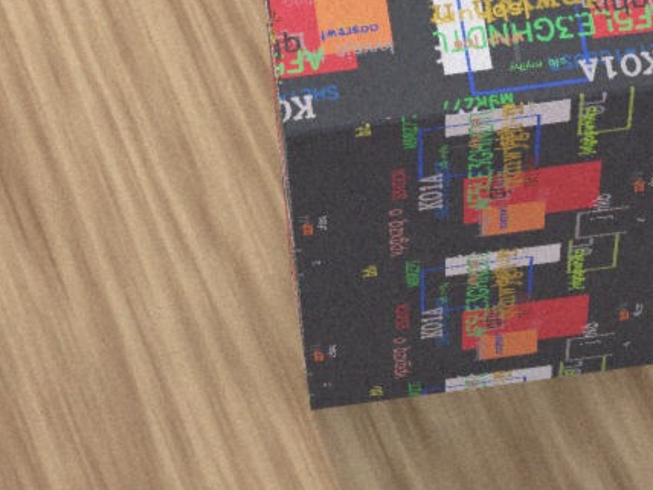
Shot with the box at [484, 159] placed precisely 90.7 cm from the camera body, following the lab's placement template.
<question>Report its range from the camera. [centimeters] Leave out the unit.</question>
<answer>90.7</answer>
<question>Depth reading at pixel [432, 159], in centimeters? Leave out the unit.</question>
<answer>90.3</answer>
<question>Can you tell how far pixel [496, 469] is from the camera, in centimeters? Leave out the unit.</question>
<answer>103.8</answer>
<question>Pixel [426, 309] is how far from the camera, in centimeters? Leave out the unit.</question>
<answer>99</answer>
